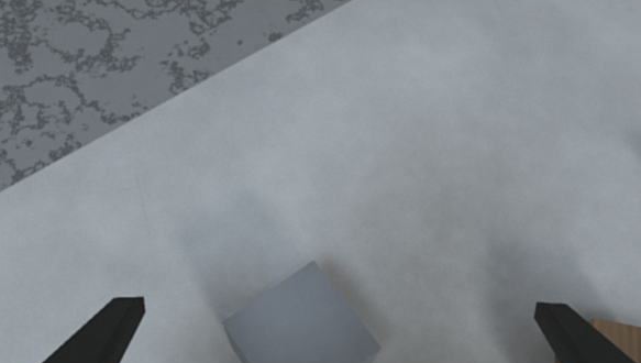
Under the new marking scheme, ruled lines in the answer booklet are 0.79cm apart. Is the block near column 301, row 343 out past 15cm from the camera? Yes
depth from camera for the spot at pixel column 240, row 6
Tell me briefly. Estimated at 119cm.
